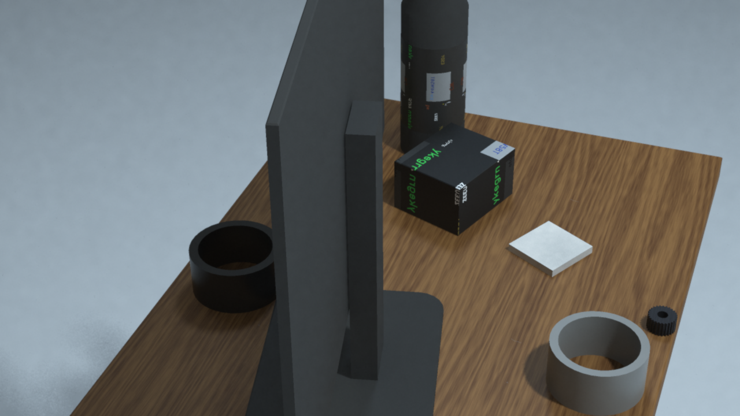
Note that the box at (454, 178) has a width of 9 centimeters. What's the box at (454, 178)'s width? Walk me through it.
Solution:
Actual size = 9.0 cm (from the question)
So the width is 9.0 cm.
